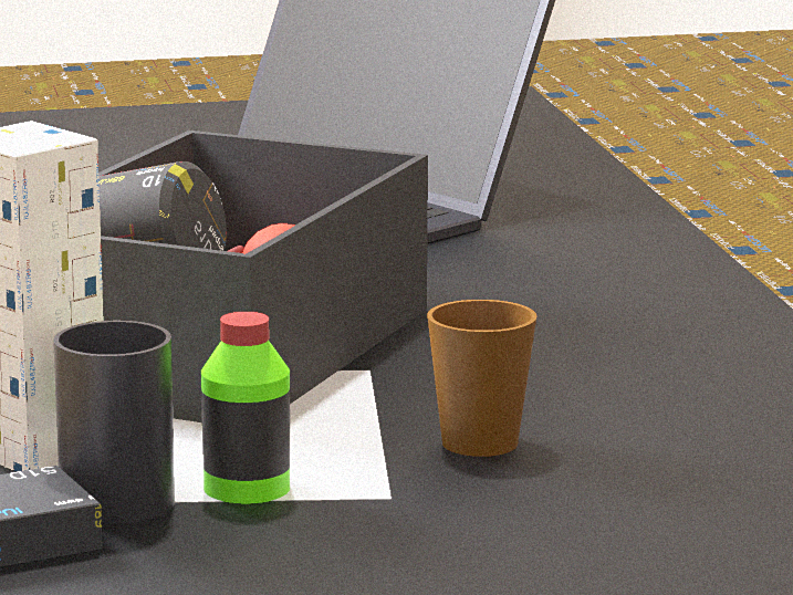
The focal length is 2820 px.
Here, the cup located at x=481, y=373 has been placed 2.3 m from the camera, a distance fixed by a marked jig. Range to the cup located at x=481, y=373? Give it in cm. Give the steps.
Distance from the camera = 230.0 cm (as stated)
So the depth is 230.0 cm.
